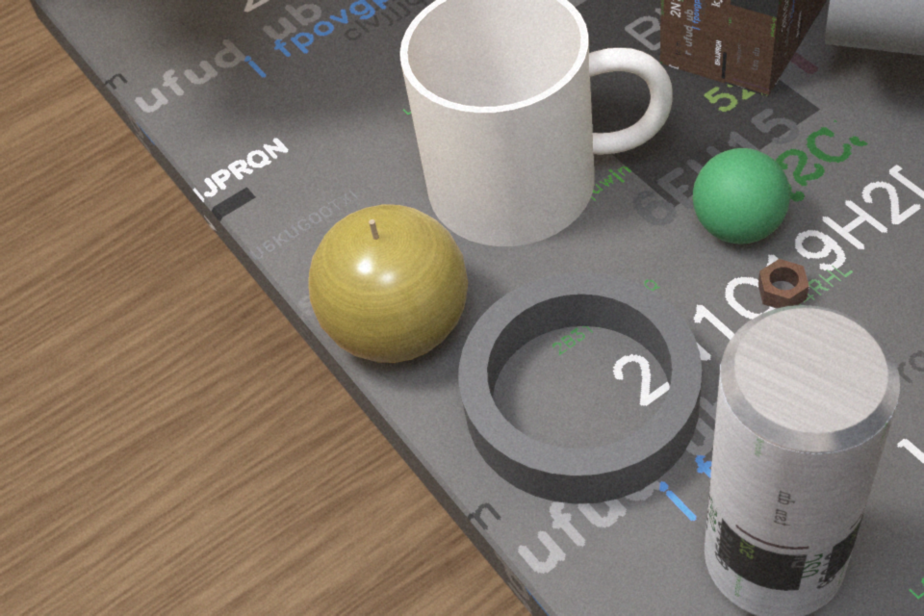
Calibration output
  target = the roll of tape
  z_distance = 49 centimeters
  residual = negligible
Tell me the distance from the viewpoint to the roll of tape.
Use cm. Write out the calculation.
Depth = 49.0 cm (given)
No estimate is needed, so the answer is 49.0 cm.
